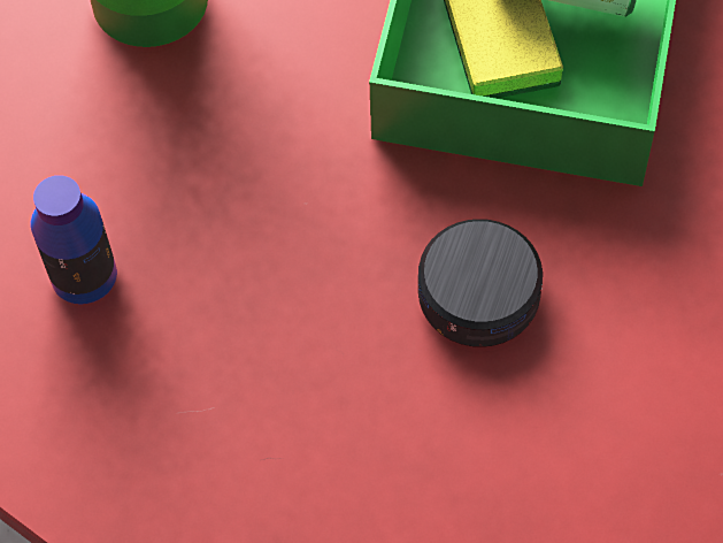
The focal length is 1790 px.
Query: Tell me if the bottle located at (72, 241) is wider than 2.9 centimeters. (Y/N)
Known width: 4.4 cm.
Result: Y
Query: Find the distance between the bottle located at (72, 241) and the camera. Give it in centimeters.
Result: 117.5 centimeters from the camera.
